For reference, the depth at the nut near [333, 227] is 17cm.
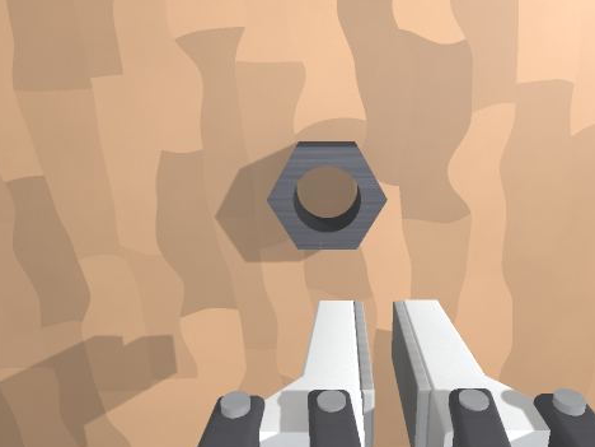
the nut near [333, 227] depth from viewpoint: 17cm
